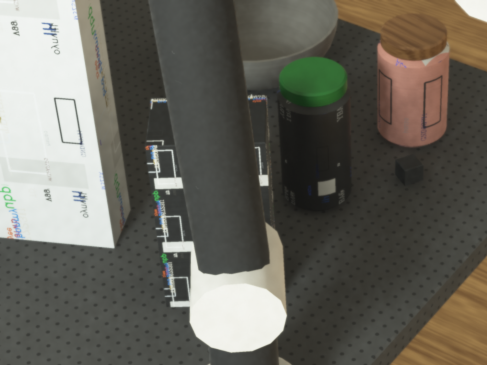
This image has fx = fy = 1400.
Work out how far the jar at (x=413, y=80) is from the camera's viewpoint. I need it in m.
It's roughly 1.31 m from the lens.

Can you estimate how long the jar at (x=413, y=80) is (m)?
Roughly 0.13 m.

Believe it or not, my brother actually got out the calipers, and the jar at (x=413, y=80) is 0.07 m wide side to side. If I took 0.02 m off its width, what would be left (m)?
Going by the figure you gave, it's 0.05 m.

